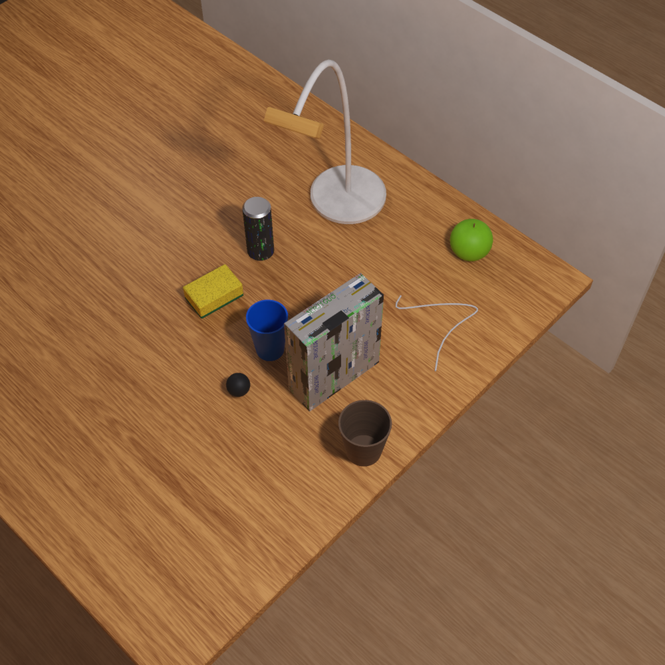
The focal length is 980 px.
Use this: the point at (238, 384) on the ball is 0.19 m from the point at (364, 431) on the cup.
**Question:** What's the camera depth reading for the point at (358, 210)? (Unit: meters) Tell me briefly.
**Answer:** 1.59 m.

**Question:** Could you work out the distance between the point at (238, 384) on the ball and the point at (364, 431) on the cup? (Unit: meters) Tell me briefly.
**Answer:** Based on your figure, 0.19 m.

